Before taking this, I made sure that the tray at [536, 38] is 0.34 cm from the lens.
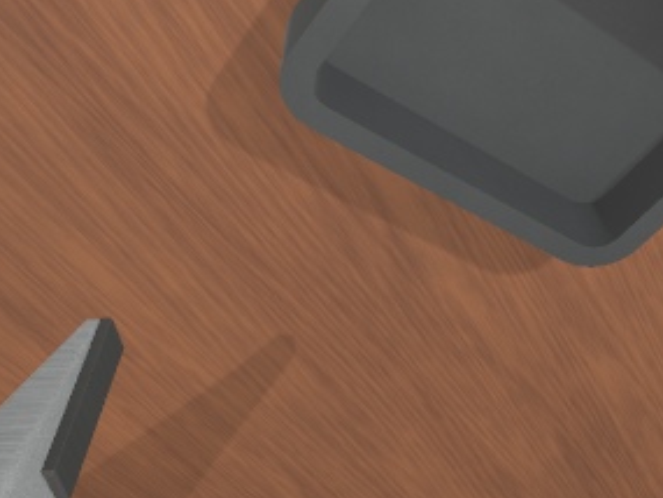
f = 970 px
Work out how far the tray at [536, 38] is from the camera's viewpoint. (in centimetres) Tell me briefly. I think there's been a mix-up: it looks like 21.9 cm, not 0.34 cm.
